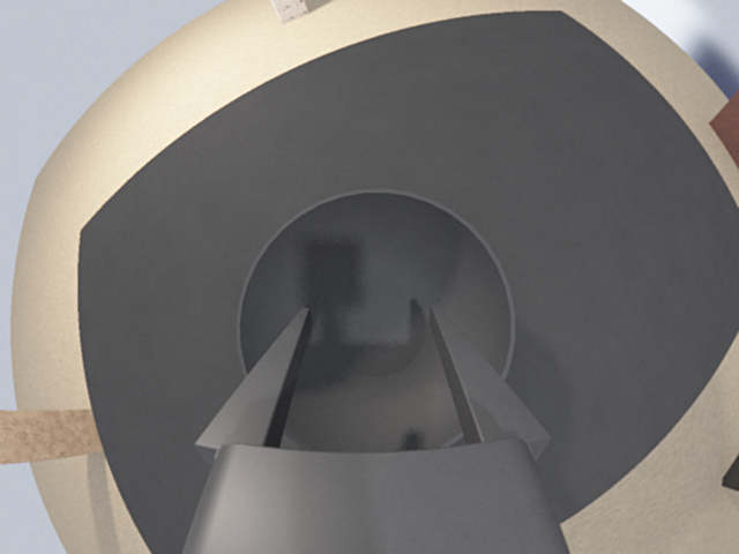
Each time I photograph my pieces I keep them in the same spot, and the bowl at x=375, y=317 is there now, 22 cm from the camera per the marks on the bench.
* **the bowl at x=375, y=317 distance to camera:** 22 cm
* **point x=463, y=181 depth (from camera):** 24.1 cm
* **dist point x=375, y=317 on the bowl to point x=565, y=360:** 16.1 cm
